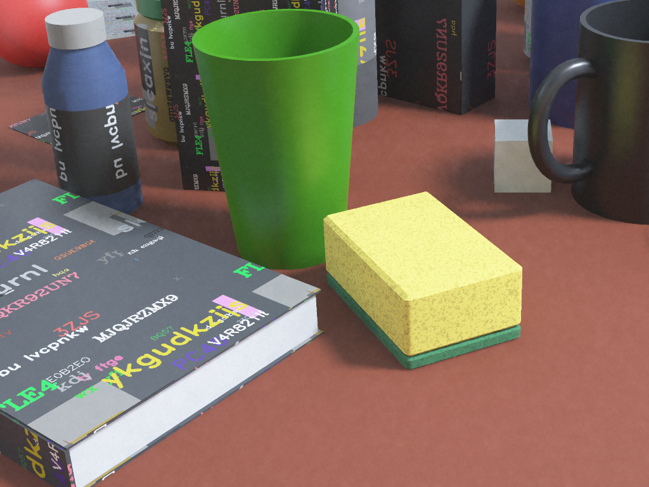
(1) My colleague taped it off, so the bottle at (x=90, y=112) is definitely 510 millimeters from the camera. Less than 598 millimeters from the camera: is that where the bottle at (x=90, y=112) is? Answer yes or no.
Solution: yes
